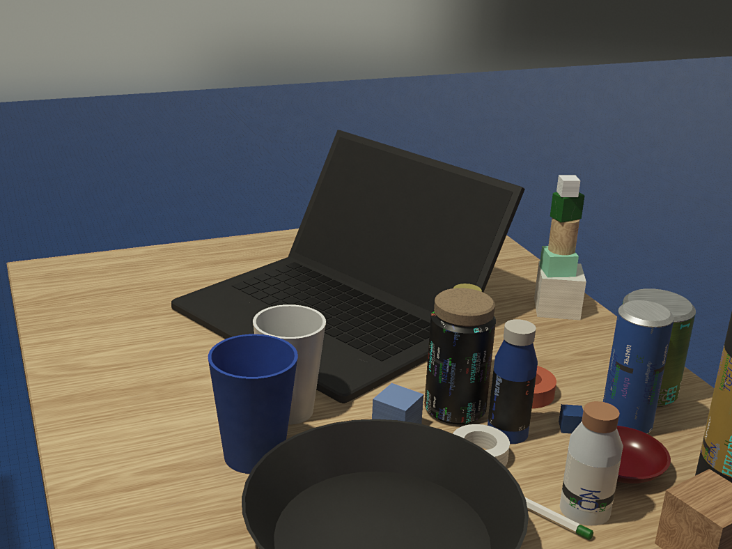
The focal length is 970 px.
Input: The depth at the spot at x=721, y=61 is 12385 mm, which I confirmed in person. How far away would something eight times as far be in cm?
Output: 9908cm
